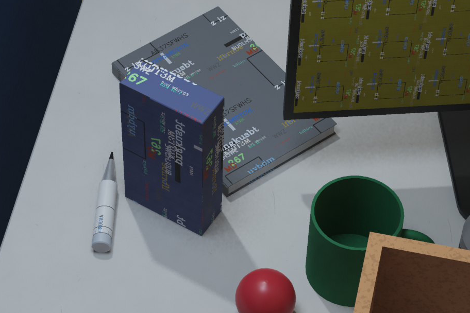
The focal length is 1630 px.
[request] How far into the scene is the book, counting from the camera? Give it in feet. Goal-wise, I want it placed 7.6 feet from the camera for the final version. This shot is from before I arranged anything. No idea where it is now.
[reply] 5.6 feet
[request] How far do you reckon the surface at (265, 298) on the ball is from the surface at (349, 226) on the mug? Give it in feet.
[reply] 0.5 feet
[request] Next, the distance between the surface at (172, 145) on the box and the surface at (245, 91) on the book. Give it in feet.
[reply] 0.7 feet
